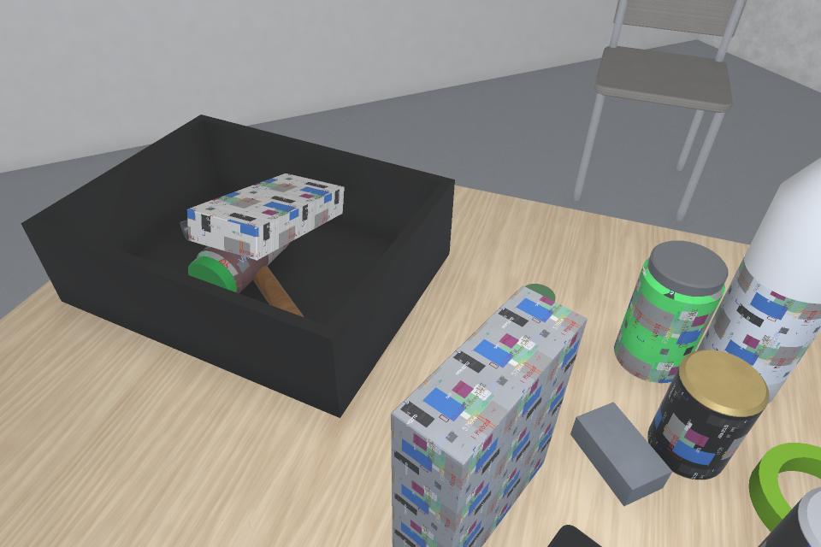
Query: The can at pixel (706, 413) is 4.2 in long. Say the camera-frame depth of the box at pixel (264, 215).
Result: 22.2 in.
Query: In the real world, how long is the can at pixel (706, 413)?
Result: 4.2 in.
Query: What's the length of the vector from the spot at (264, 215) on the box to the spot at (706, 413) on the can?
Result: 16.3 in.
